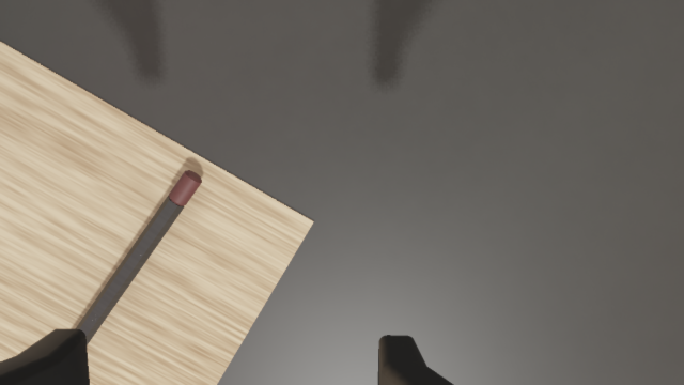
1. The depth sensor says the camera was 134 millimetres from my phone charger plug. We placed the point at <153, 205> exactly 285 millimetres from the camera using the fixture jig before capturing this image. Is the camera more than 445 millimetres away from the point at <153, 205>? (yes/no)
no
